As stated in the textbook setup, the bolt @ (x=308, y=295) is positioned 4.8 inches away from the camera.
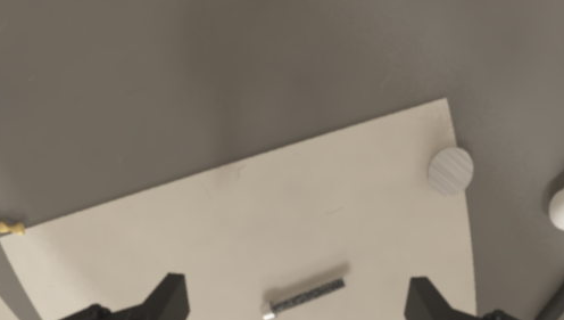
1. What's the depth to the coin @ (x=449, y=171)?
4.4 inches
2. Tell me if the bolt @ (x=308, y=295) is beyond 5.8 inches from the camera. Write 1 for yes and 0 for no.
0
